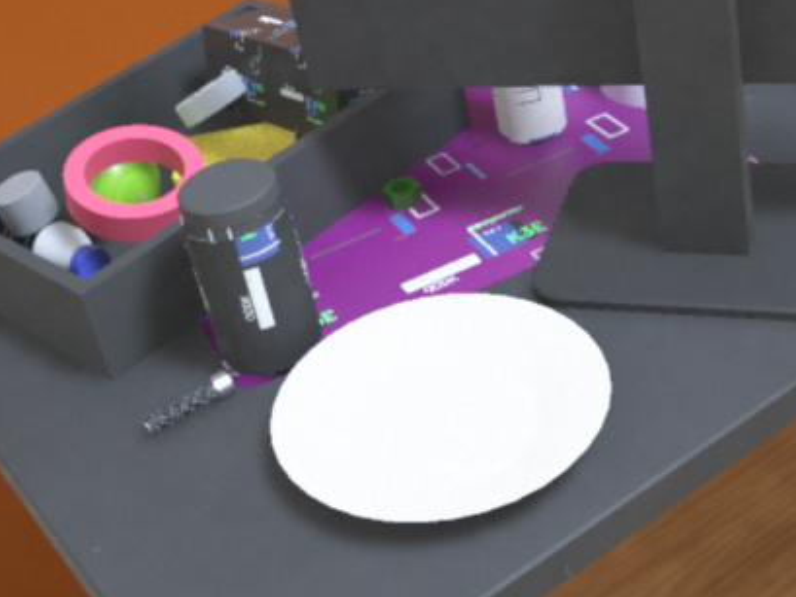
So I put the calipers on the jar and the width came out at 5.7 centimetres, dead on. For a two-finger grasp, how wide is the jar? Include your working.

Physical size ~ 5.7 cm (your figure)
Answer: 5.7 cm
